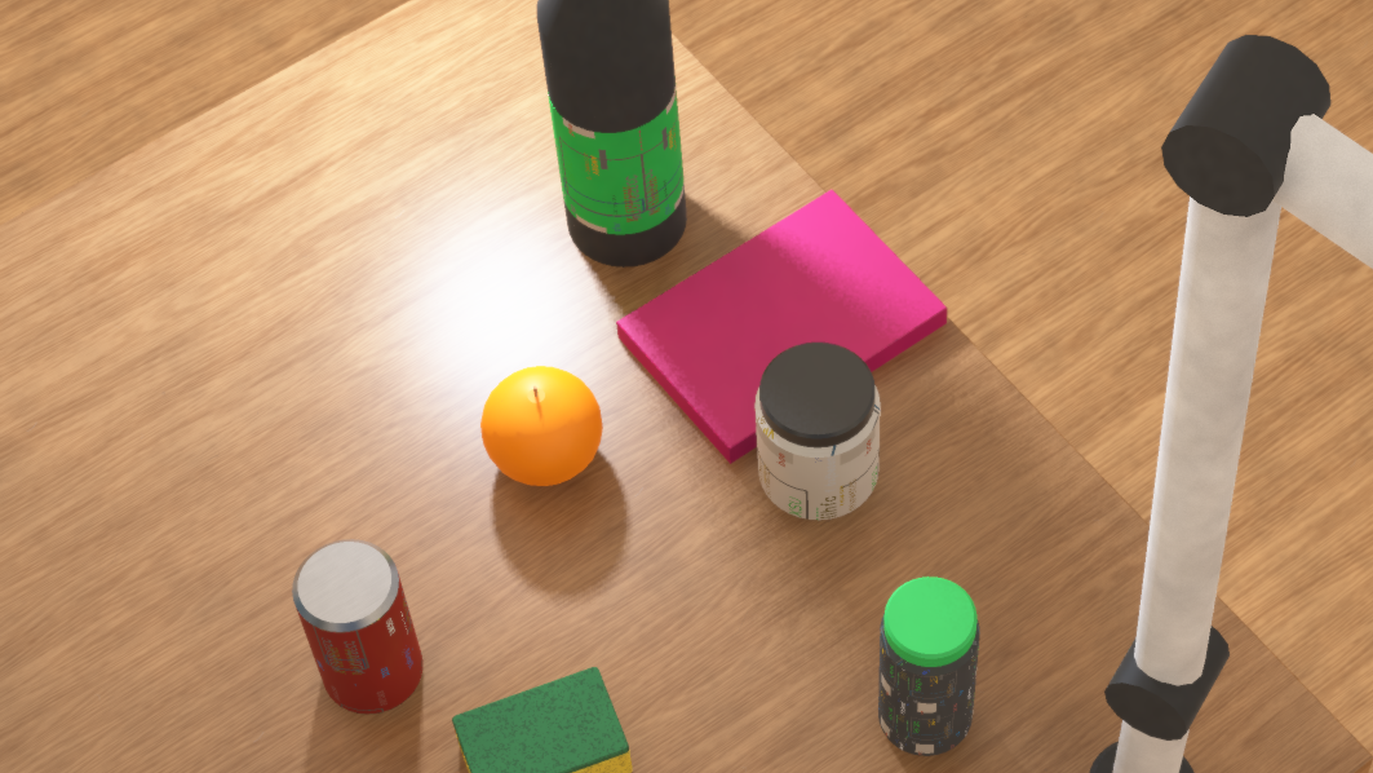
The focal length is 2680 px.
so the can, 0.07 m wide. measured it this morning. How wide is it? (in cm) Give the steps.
Real size = 7.0 cm, as given
So the width is 7.0 cm.
